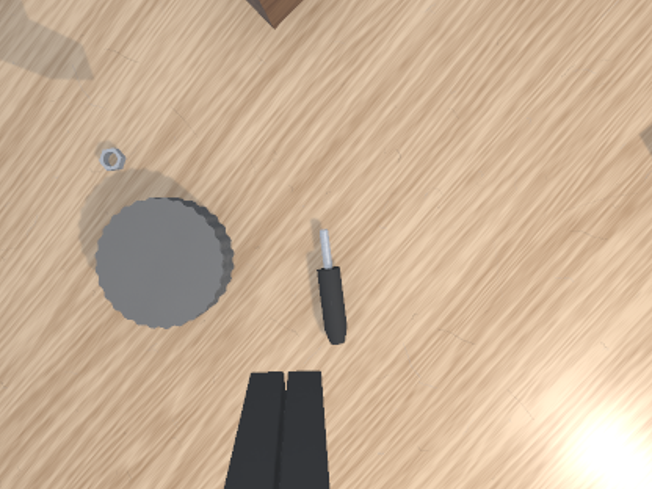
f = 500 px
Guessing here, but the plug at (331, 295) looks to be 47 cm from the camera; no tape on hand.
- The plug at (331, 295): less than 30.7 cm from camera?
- yes
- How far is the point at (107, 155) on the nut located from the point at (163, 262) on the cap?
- 6.1 cm
